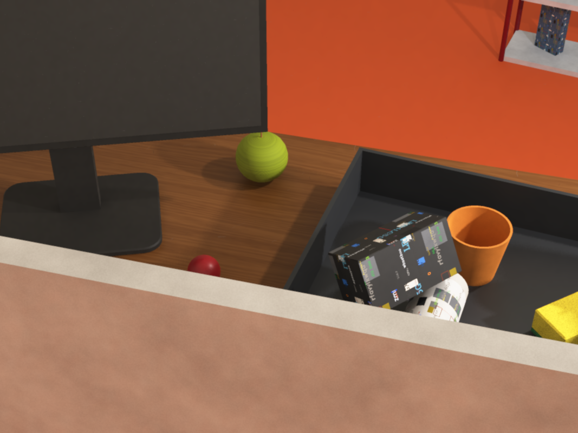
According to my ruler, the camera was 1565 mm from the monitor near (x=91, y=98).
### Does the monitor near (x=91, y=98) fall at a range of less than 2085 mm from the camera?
yes

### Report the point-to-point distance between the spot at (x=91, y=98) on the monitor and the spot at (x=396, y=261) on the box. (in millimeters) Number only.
546

